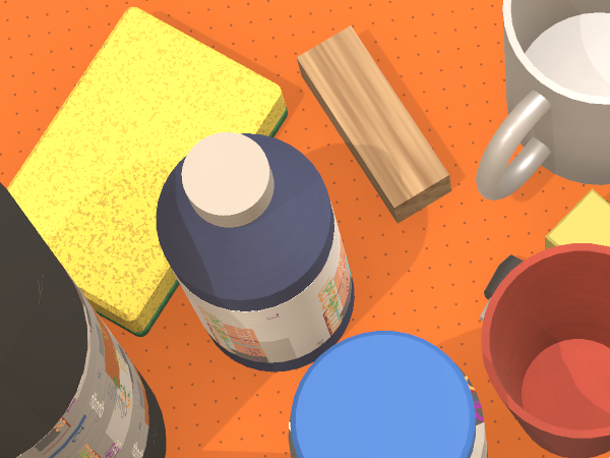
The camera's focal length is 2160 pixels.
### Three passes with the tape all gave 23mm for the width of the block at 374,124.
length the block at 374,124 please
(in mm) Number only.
65

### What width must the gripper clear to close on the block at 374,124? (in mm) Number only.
23

